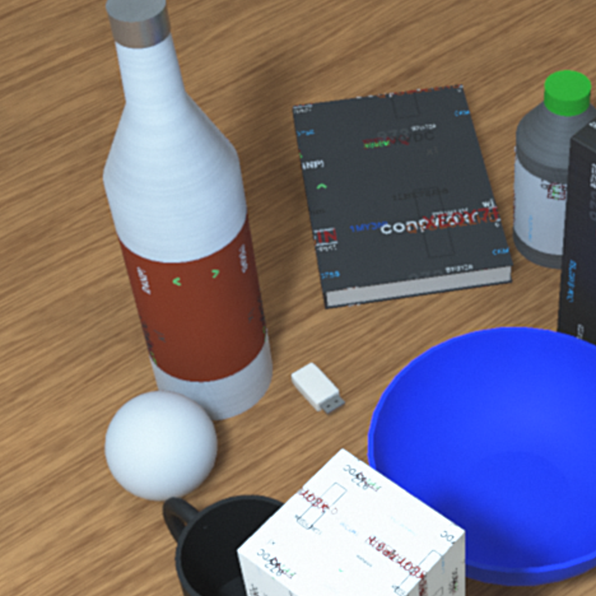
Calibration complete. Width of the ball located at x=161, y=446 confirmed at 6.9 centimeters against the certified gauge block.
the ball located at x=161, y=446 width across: 6.9 centimeters
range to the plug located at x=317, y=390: 101.1 centimeters
